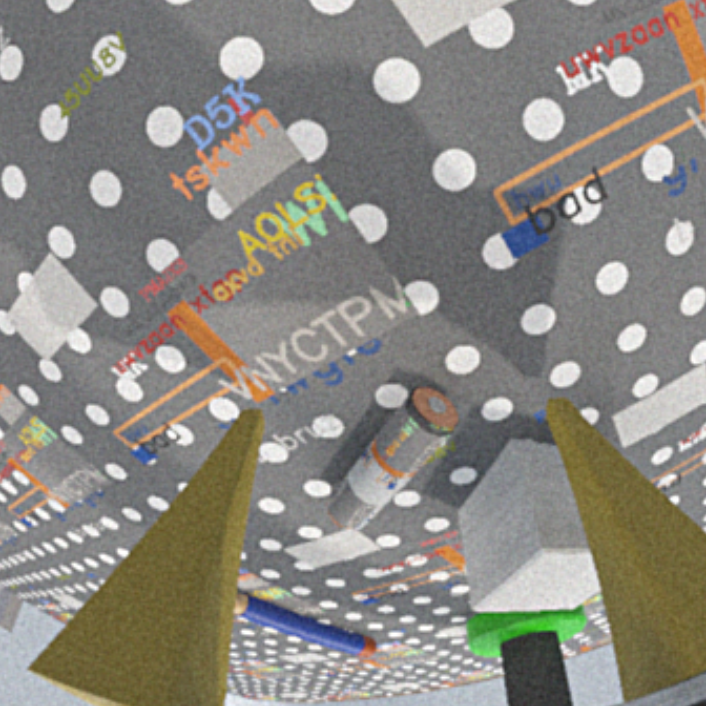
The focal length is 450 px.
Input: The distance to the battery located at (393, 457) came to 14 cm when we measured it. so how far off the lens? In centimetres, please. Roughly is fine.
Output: 14
